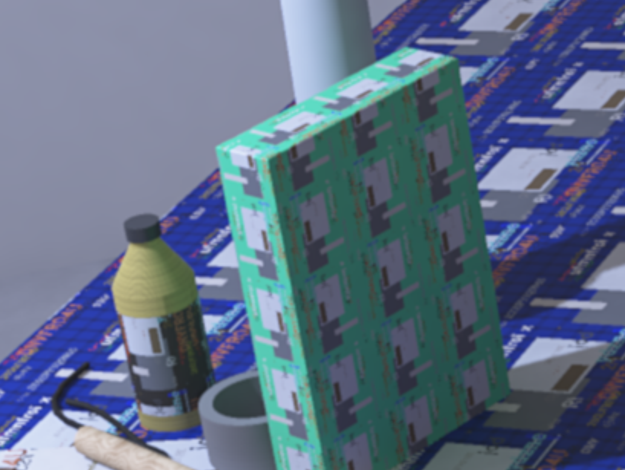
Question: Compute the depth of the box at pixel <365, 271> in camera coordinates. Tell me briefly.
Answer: It's 2.78 m away.

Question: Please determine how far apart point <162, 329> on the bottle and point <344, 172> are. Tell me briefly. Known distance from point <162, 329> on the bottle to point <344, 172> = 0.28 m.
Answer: 0.28 m, as you mentioned.

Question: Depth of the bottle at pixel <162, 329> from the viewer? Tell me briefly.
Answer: The camera is 3.01 m from the bottle at pixel <162, 329>.

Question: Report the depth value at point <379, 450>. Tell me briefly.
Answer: The camera is 2.9 m from point <379, 450>.

